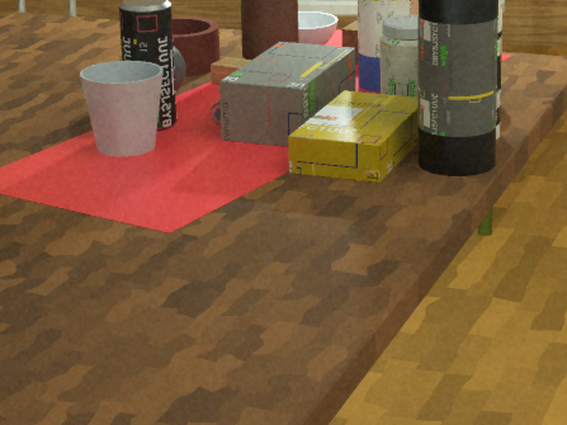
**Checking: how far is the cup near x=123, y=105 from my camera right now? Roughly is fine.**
Approx. 1.6 m

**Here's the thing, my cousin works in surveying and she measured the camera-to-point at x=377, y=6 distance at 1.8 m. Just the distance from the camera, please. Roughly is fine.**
1.8 m

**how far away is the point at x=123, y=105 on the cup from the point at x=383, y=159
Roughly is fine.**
Approx. 0.3 m

